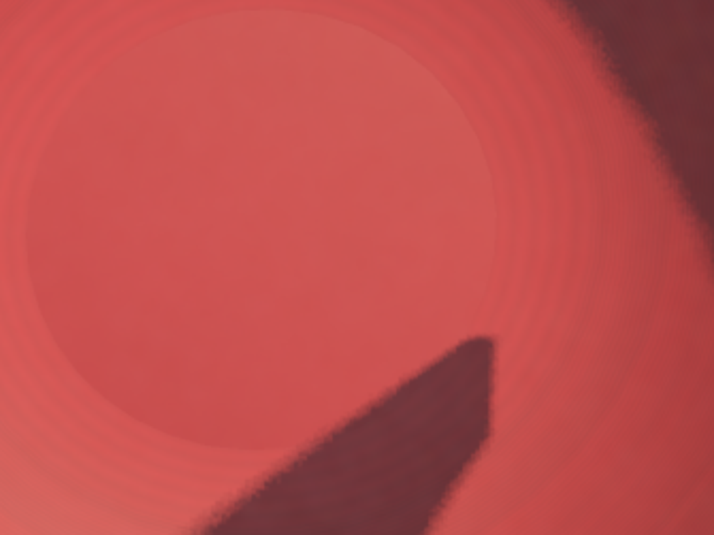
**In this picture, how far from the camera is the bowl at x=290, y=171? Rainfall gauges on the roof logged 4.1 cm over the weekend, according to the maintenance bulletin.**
roughly 16.1 cm

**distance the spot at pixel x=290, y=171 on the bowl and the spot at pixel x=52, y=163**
roughly 3.3 cm

